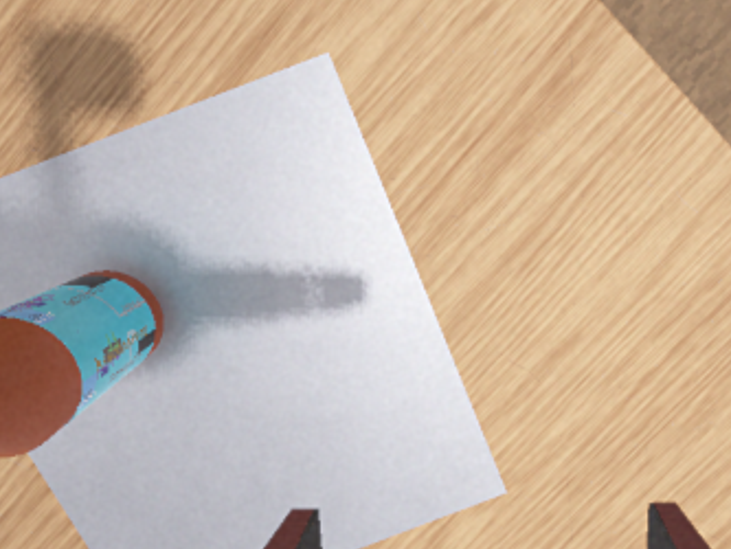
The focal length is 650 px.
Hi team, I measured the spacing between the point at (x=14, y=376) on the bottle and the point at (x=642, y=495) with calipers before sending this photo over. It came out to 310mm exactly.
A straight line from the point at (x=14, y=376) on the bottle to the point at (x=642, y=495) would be 310mm long.
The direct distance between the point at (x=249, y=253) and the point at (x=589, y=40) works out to 195mm.
